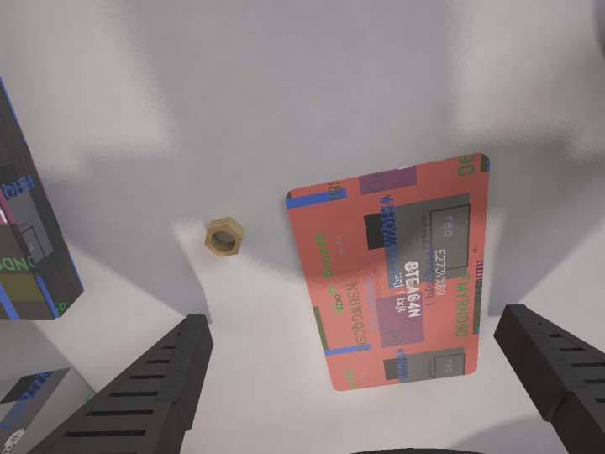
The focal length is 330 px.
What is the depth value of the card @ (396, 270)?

0.101m.

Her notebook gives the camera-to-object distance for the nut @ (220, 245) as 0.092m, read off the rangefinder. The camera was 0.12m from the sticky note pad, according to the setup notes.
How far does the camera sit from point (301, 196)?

0.086m.

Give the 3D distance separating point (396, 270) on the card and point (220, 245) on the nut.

0.051m.

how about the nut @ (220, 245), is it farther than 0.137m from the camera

No.

